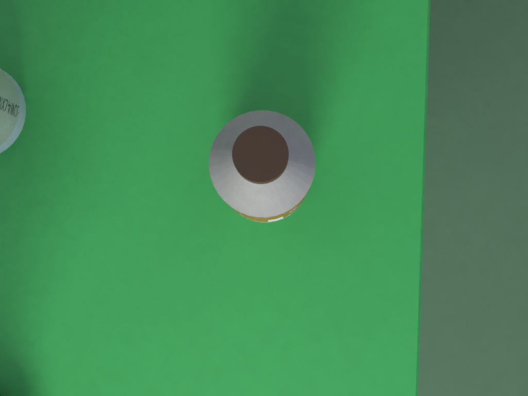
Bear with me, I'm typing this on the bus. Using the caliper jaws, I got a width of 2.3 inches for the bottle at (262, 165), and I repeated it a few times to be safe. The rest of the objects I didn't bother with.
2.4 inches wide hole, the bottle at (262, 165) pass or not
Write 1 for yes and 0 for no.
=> 1
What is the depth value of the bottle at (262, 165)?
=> 15.3 inches.
